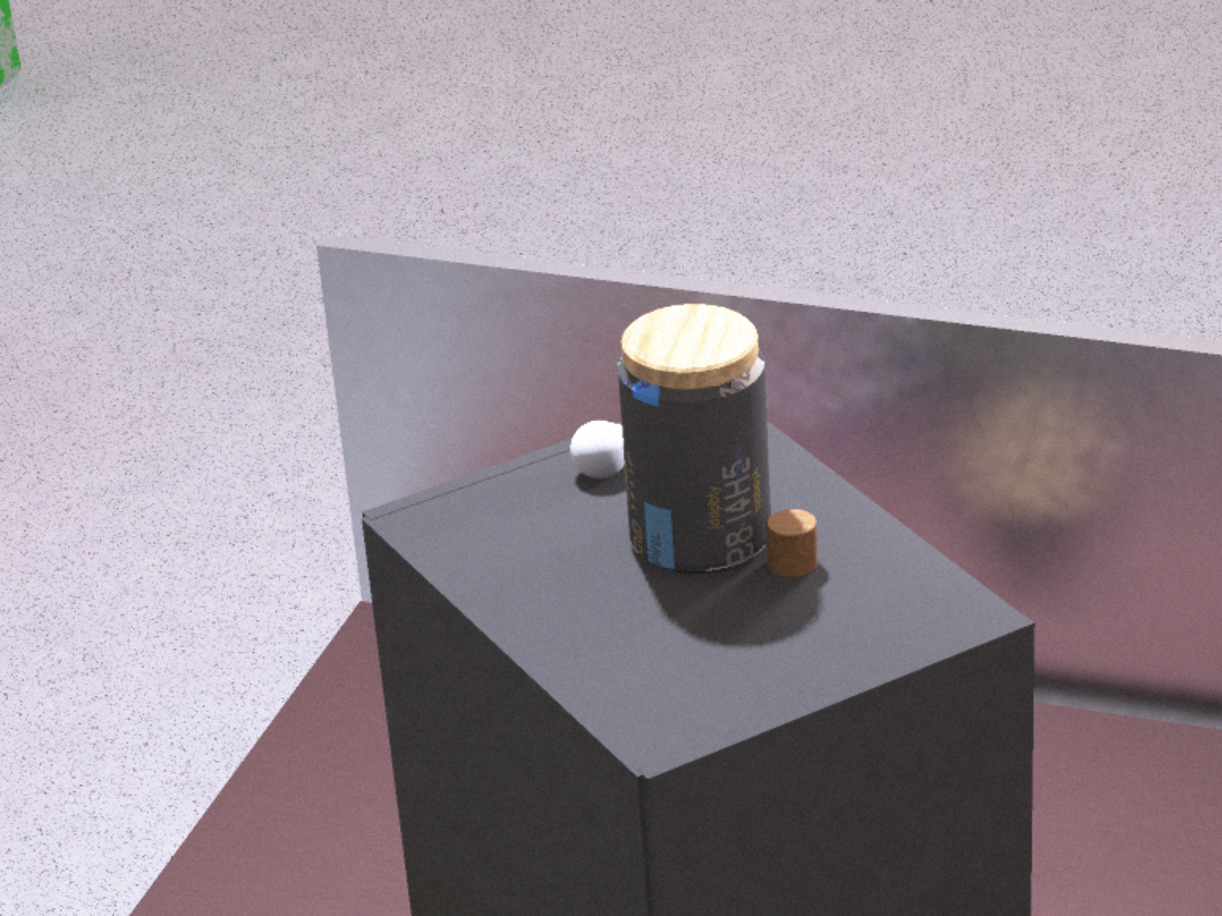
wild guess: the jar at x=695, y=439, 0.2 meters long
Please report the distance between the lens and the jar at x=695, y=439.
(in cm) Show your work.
Actual size ≈ 16.1 cm
Endpoints: (686, 306), (704, 571)
Apparent size = sqrt((704 - 686)^2 + (571 - 306)^2) = 266 px
Focal length ≈ 3420 px
Depth = focal length * actual size / apparent size = 3420 * 16.1 / 266 = 207.0 cm
